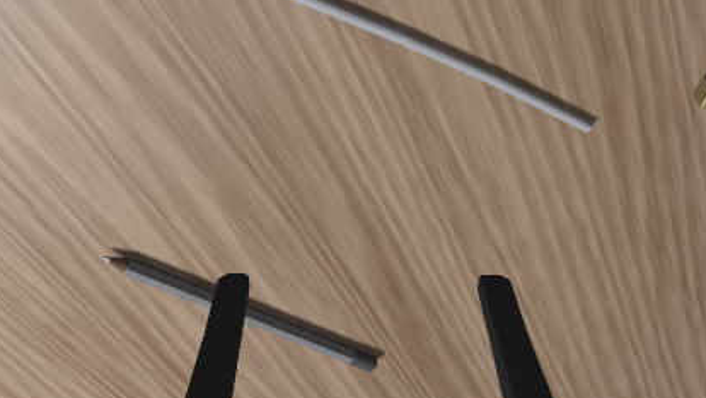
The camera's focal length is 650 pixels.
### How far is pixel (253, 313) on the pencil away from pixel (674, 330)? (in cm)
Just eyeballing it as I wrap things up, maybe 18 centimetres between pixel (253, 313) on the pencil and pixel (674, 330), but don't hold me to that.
18.4 centimetres

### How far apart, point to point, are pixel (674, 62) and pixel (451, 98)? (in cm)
7.2 centimetres

